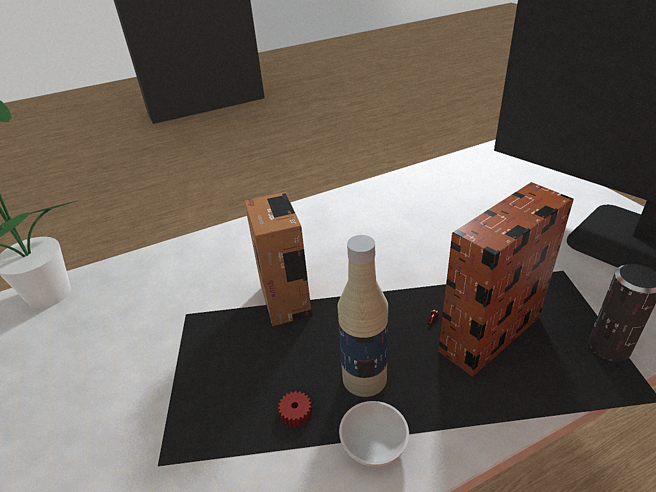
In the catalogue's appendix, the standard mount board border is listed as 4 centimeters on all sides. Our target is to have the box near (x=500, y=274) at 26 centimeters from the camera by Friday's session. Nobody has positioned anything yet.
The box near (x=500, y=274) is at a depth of 56 centimeters.
